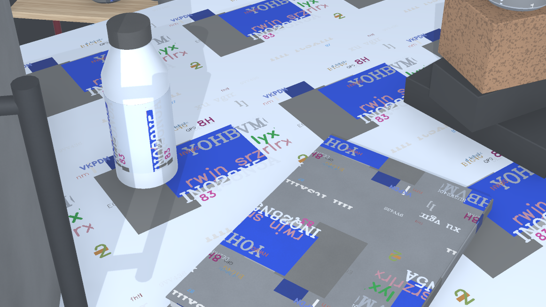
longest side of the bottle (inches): 5.4
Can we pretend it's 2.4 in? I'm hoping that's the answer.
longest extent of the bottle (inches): 5.4
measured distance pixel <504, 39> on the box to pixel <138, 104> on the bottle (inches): 10.6
